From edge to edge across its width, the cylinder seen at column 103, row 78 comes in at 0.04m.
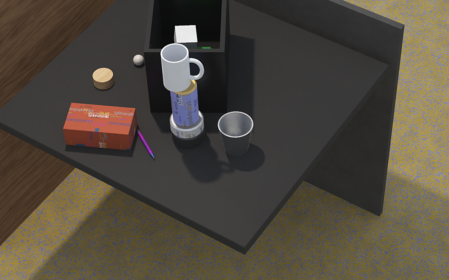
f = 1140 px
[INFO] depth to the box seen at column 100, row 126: 2.18m.
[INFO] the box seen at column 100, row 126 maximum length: 0.14m.
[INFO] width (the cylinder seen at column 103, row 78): 0.04m.
